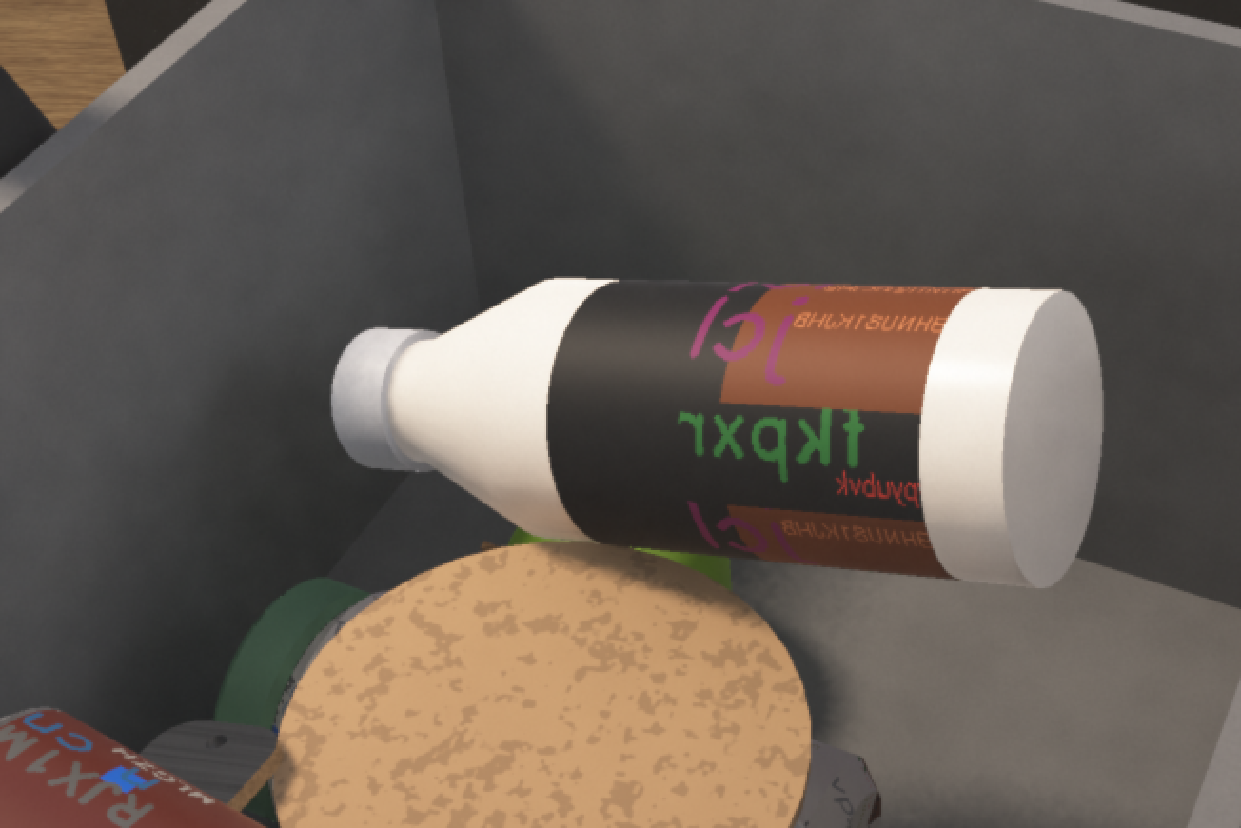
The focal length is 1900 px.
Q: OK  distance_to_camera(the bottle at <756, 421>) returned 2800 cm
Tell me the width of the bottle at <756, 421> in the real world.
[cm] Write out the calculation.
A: 2800 cm can't be right, so I'll go by the picture.
Distance ≈ 35.7 cm
Opposite edges: (704, 554), (729, 281)
Apparent size = √((729 - 704)² + (554 - 281)²) = 274 px
Real size = distance × apparent size / focal length = 35.7 × 274 / 1900 = 5.1 cm
